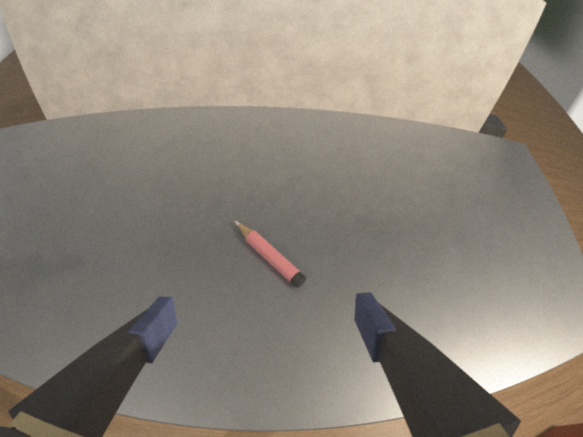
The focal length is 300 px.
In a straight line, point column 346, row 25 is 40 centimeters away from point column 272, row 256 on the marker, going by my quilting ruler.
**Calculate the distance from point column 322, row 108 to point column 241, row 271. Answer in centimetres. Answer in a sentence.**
From point column 322, row 108 to point column 241, row 271 it is 41.7 centimetres.

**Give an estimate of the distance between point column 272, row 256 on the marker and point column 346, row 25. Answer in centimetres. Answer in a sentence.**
Between point column 272, row 256 on the marker and point column 346, row 25, the distance is 40 centimetres.

